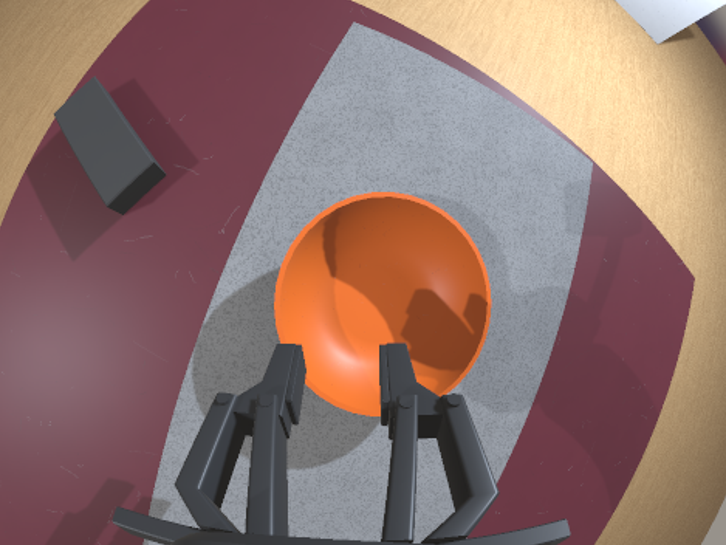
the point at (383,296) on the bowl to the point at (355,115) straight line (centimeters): 13
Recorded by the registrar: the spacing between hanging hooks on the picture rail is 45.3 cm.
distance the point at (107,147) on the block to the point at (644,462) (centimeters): 223.1
